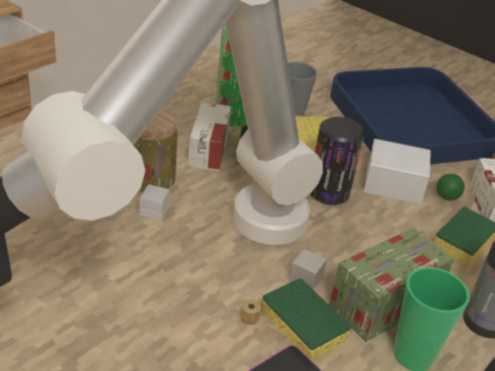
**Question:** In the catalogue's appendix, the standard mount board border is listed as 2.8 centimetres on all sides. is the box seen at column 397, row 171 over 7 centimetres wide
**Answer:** yes

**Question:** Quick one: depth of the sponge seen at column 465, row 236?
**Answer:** Depth: 100.4 centimetres.

